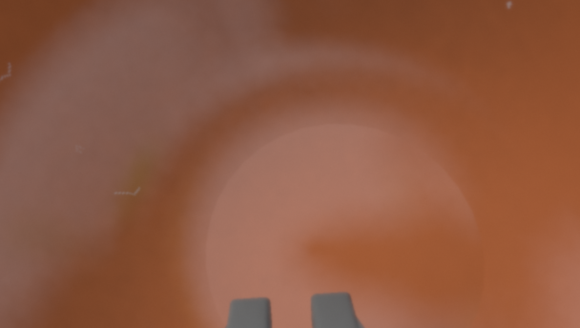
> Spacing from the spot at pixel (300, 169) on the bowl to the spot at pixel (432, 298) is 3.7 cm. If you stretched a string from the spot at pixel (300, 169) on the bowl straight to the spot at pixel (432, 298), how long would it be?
3.7 cm
